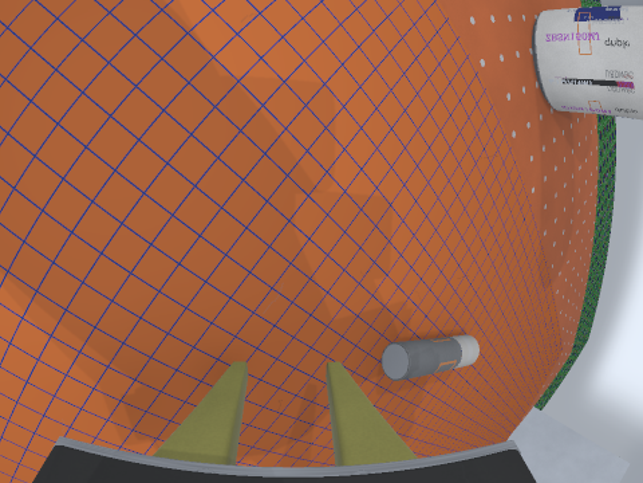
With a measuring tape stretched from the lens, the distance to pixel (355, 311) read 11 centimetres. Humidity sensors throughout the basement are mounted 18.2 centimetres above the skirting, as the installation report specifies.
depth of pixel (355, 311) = 11 centimetres
